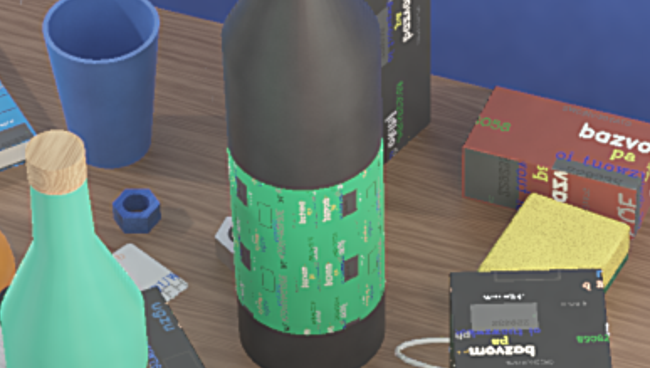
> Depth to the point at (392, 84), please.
2.13 m
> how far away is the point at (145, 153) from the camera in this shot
2.18 m
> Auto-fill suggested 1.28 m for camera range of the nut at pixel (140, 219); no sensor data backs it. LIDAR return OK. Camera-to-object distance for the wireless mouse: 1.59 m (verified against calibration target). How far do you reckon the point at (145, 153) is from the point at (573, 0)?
0.38 m
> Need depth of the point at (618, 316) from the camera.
2.06 m
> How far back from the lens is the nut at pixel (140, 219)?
2.12 m
